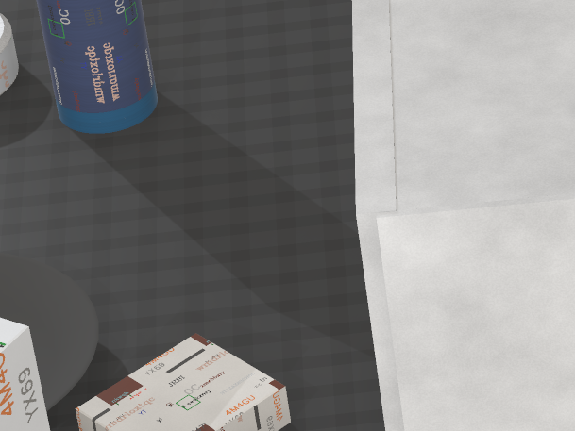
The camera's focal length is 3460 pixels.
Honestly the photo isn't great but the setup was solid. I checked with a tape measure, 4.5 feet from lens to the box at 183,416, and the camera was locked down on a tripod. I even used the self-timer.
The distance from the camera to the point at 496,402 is 3.8 feet.
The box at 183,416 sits 4.5 feet from the camera.
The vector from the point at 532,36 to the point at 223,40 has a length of 1.5 feet.
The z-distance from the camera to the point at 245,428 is 4.5 feet.
